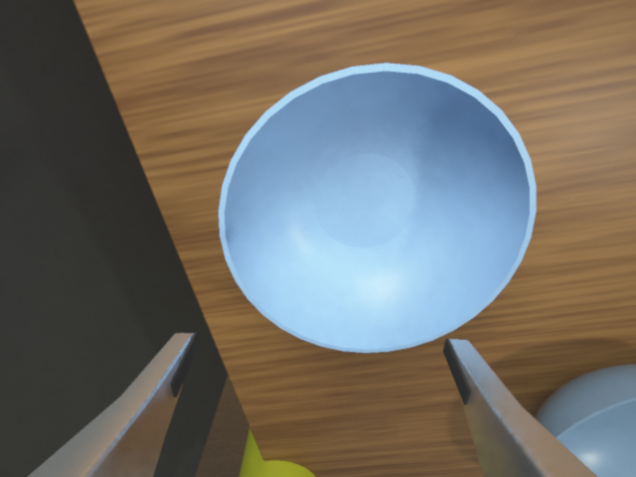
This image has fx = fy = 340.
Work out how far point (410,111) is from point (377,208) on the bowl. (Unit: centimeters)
6.6
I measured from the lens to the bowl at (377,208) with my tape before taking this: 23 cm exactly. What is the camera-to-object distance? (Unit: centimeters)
23
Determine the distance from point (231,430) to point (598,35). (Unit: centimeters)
194.6
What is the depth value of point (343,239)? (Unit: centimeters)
24.1
